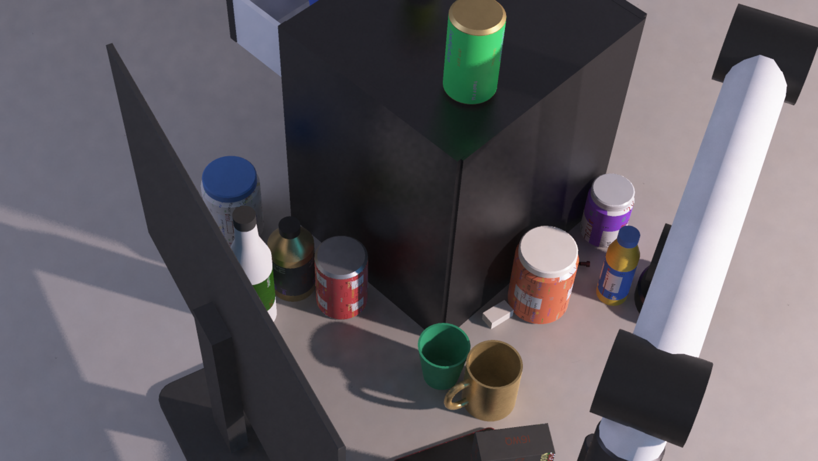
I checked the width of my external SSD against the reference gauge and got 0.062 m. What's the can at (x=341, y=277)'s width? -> 0.07 m.
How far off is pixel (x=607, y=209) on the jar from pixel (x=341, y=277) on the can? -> 0.41 m.
